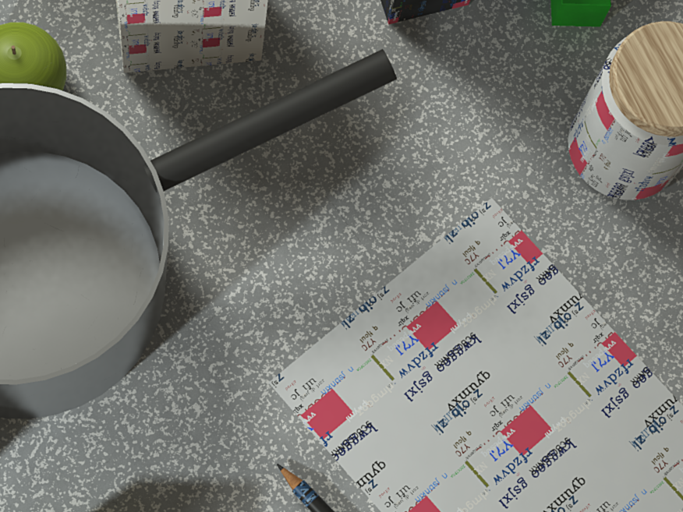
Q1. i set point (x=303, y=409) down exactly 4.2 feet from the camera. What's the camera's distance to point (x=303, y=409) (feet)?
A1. The camera is 4.2 feet from point (x=303, y=409).

